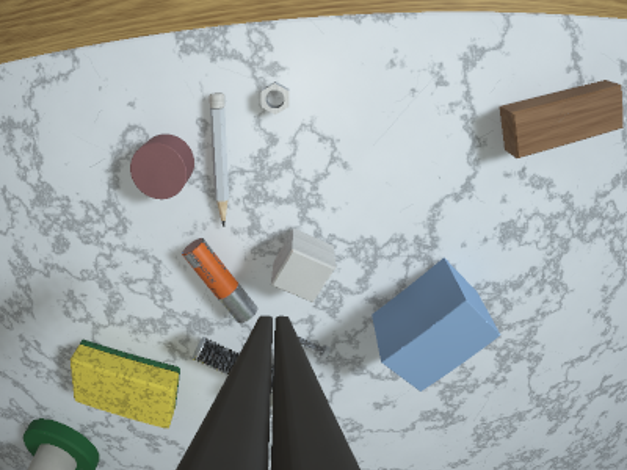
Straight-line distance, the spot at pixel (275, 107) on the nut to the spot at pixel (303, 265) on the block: 96 mm.
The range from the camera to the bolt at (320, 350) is 336 mm.
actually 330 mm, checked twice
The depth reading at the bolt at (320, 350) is 330 mm.
